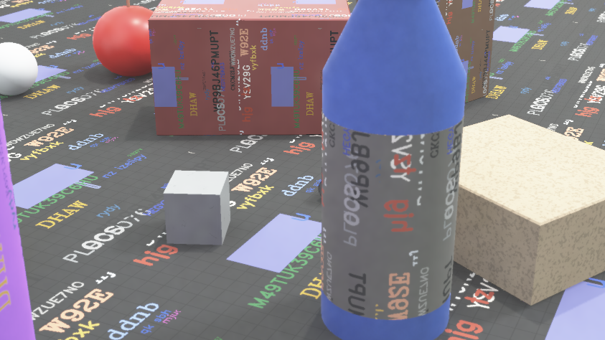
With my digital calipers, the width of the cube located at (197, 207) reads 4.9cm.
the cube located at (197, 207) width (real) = 4.9cm.
